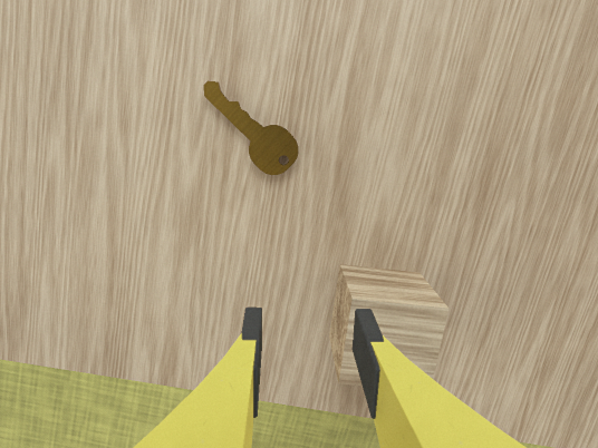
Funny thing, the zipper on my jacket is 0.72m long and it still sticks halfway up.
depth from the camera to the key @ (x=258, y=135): 0.17m
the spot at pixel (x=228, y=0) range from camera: 0.16m
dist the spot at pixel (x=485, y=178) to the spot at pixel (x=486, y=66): 0.04m
